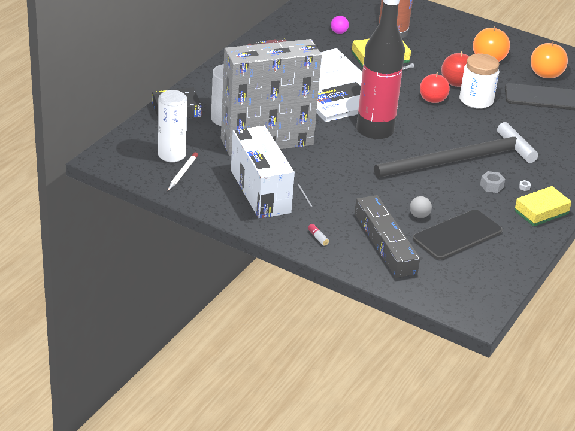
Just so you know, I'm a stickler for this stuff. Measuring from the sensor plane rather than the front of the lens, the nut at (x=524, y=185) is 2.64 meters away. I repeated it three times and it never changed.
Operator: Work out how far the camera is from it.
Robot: The depth is 2.64 meters.
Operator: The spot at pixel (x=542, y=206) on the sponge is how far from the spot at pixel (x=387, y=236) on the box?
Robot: Straight line: 0.34 meters.
